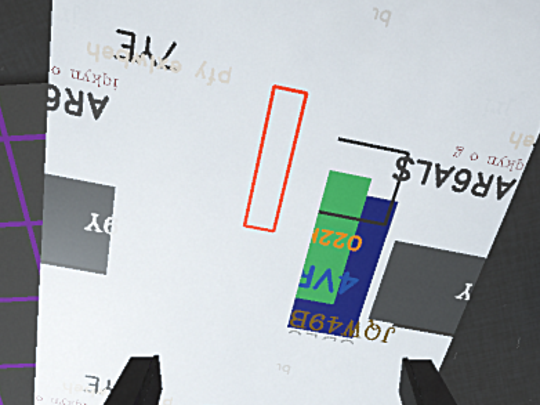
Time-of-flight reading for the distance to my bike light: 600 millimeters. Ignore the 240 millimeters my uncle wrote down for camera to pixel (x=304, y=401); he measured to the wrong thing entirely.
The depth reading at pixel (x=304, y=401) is 289 millimeters.
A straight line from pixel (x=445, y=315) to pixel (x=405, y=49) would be 136 millimeters long.
